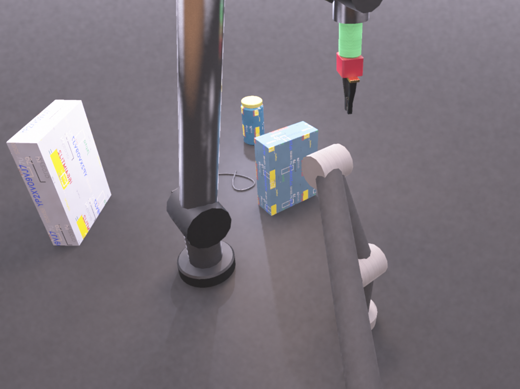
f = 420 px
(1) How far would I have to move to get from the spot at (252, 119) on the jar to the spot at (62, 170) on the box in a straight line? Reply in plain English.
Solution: Looks like 23 inches.
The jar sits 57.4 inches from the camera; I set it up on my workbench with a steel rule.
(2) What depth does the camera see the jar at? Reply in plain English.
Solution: The depth is 57.4 inches.
